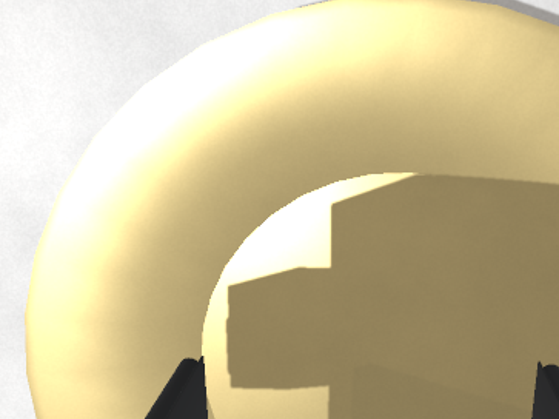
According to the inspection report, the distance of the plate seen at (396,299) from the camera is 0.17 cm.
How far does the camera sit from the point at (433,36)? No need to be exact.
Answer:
0.14 m
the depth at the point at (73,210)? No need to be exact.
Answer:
0.17 m
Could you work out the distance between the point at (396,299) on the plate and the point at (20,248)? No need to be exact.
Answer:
0.11 m
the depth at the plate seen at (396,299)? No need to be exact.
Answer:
That 0.17 cm doesn't fit this picture. I'd estimate 0.17 m.
